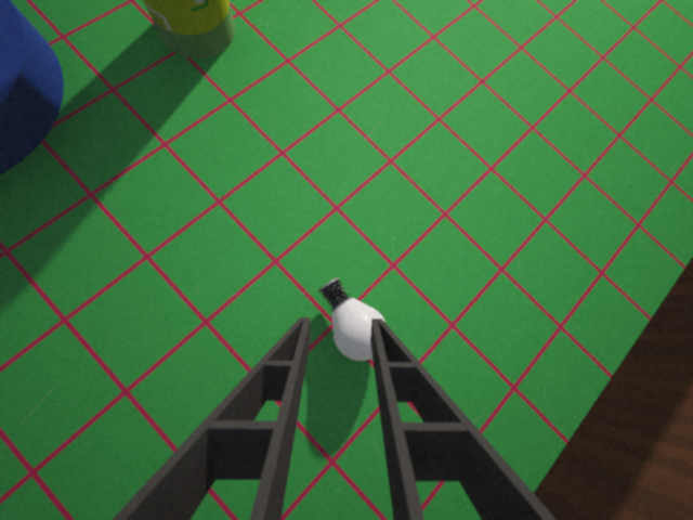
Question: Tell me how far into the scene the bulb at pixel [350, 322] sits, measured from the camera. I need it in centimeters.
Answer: Its depth is about 13.6 cm.

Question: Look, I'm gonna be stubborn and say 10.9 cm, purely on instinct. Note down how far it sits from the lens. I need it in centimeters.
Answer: The bulb at pixel [350, 322] sits about 13.6 cm away.

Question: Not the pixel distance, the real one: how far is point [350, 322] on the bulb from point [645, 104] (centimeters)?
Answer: 25.3 cm or so.

